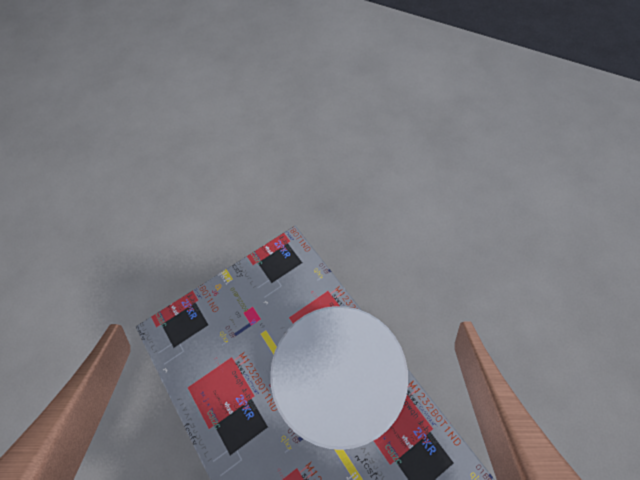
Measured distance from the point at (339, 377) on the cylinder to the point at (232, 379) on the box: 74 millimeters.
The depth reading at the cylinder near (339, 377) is 102 millimeters.
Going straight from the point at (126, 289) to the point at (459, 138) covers 210 millimeters.
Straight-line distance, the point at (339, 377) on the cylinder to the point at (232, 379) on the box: 74 millimeters.
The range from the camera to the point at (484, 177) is 237 millimeters.
